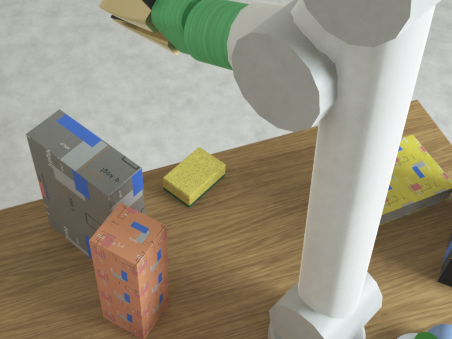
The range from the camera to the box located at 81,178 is 87.6cm.
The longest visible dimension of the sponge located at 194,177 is 9.4cm.
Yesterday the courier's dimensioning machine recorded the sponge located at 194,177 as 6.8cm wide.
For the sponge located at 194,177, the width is 6.8cm.
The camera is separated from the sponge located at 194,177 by 119.1cm.
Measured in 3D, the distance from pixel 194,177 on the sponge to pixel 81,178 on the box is 29.2cm.
